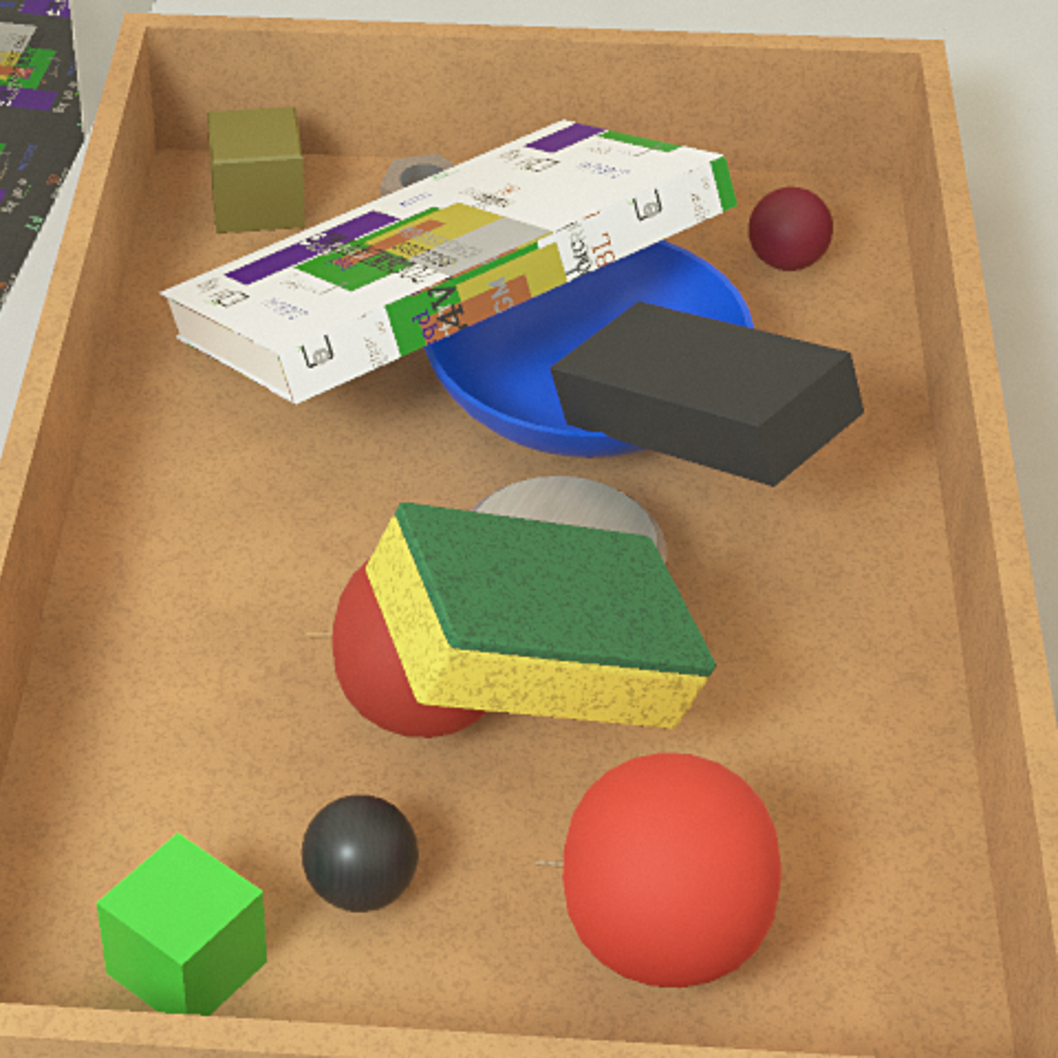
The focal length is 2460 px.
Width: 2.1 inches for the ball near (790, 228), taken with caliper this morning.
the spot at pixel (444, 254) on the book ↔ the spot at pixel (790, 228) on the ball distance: 10.5 inches
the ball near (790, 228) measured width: 2.1 inches
